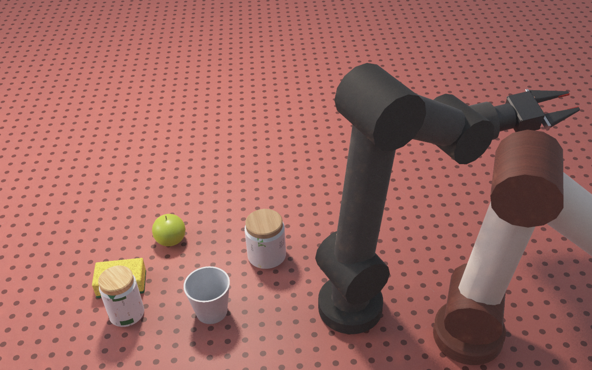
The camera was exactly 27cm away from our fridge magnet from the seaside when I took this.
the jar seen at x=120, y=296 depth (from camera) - 117.7cm
